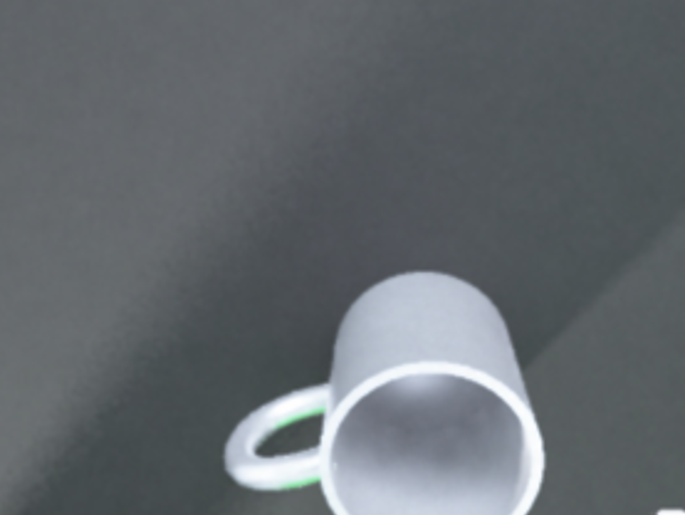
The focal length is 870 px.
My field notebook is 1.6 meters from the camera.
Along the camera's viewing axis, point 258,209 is 0.32 meters out.
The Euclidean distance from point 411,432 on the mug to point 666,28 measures 0.175 meters.
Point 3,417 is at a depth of 0.353 meters.
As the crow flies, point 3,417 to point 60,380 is 0.029 meters.
